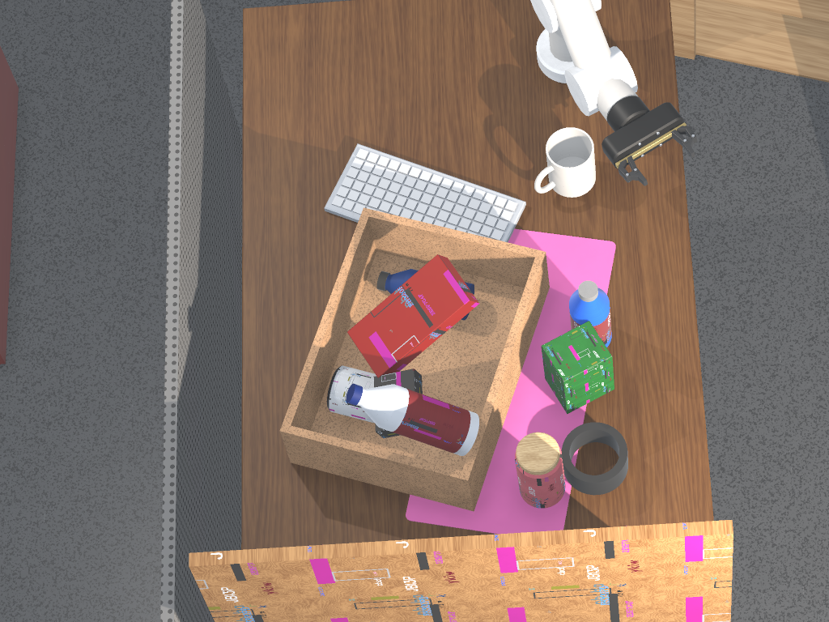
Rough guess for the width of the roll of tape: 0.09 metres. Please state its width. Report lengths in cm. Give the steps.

Depth ≈ 402.9 cm
Edge pixels: (563, 458), (627, 458)
Apparent span = 627 - 563 = 64 px
Focal length ≈ 2650 px
Real span = depth · apparent span / focal length = 402.9 · 64 / 2650 = 9.7 cm
